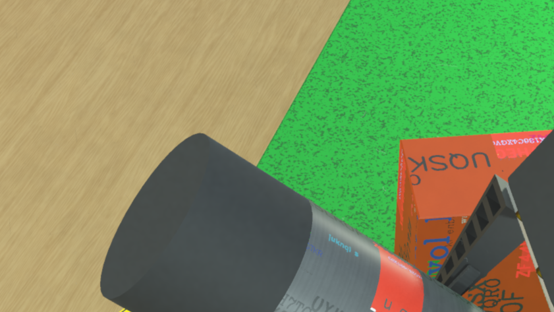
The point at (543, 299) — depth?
roughly 788 millimetres
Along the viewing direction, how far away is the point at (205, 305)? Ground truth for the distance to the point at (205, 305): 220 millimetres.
220 millimetres
